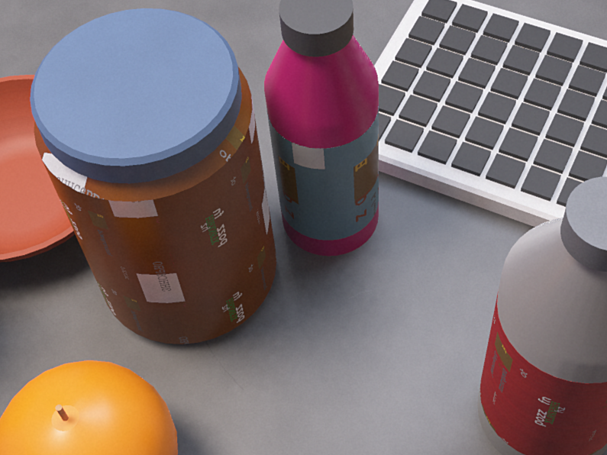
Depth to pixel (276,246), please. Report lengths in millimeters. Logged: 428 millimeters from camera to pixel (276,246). 428 millimeters
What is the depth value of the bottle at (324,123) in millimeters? 353 millimeters
